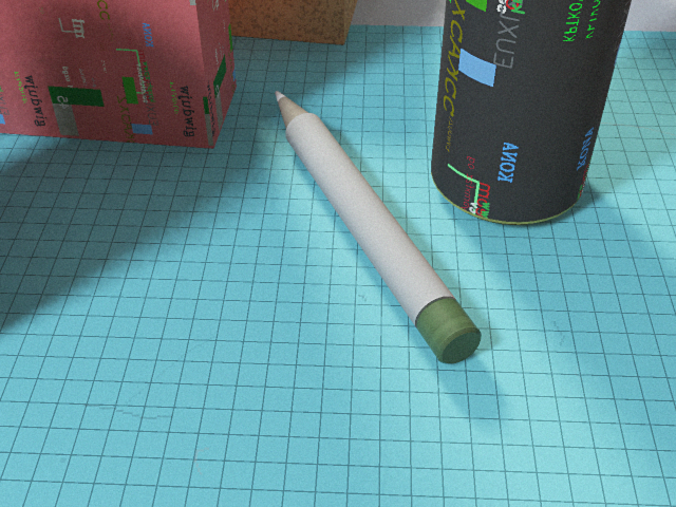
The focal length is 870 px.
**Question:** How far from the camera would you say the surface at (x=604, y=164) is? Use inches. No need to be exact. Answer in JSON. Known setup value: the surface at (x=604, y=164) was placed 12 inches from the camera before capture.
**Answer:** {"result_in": 12}

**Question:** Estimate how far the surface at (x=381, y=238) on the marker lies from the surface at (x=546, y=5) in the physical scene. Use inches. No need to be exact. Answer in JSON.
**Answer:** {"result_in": 3}

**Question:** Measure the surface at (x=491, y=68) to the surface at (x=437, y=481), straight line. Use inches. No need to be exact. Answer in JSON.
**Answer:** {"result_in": 4}

